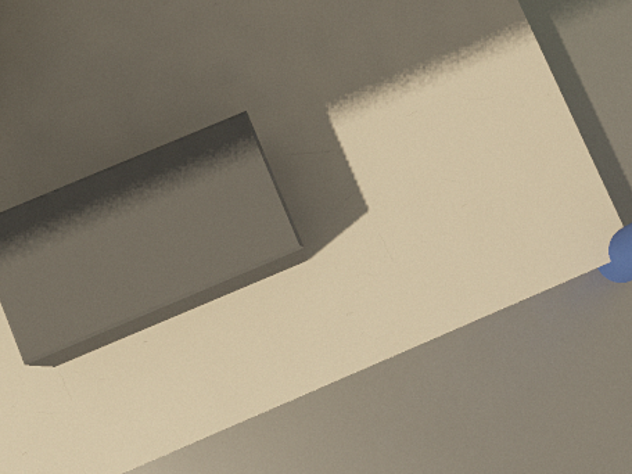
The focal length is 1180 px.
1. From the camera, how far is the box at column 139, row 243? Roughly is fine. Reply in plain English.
Somewhere near 26 cm.
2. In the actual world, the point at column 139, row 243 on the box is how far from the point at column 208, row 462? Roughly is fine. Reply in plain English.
Approximately 7 cm.
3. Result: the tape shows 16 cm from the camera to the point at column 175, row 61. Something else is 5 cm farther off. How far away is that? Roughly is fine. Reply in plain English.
It works out to 21 cm.
